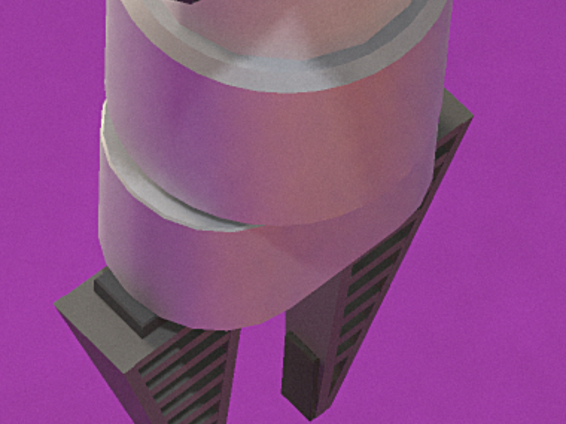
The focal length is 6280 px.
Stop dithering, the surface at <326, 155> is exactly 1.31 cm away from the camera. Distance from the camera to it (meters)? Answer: Roughly 1.31 m. The 1.31 cm figure must have the wrong number or unit.
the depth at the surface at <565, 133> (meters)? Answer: 2.71 m.
